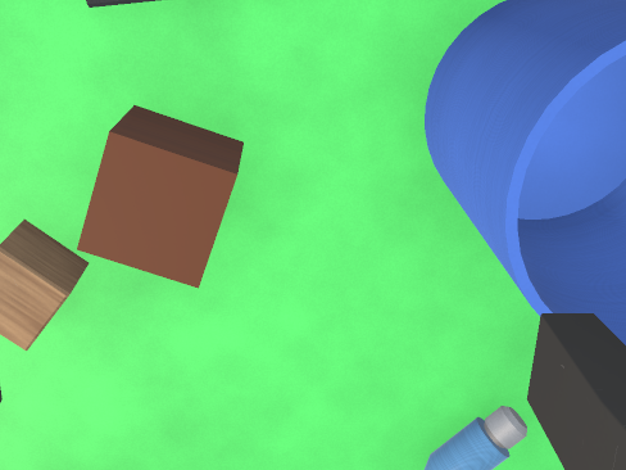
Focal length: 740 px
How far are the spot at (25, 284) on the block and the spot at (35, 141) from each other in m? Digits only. 0.057
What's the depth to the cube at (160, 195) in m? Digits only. 0.249
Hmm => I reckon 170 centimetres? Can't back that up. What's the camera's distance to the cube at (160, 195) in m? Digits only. 0.249
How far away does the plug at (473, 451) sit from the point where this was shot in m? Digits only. 0.323
